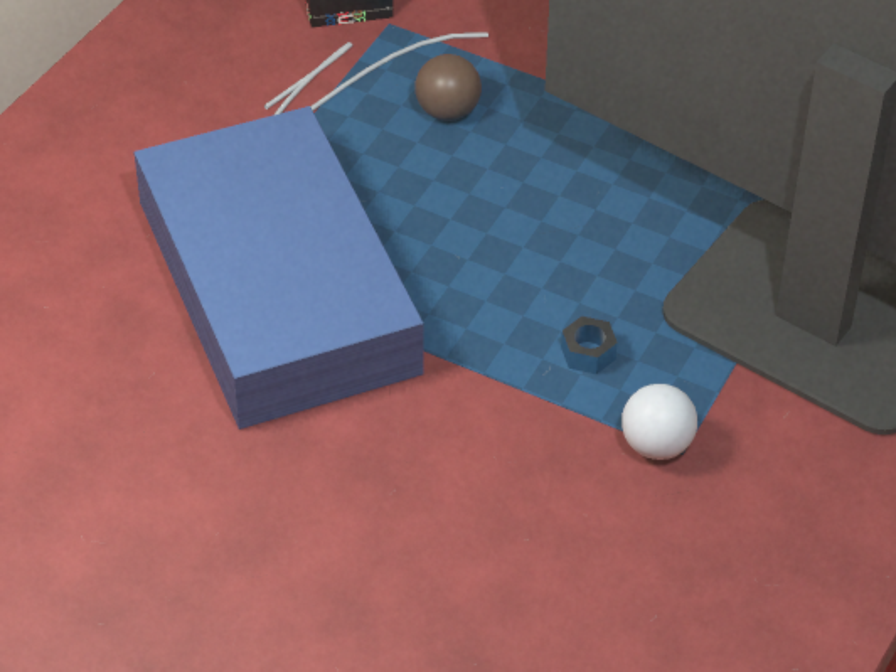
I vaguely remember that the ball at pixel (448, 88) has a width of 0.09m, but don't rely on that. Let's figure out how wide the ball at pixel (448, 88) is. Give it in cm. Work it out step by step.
Depth ~ 201.9 cm
Edge pixels: (425, 64), (472, 110)
Apparent span = sqrt((472 - 425)**2 + (110 - 64)**2) = 66 px
Focal length ~ 2390 px
Real span = depth * apparent span / focal length = 201.9 * 66 / 2390 = 5.6 cm
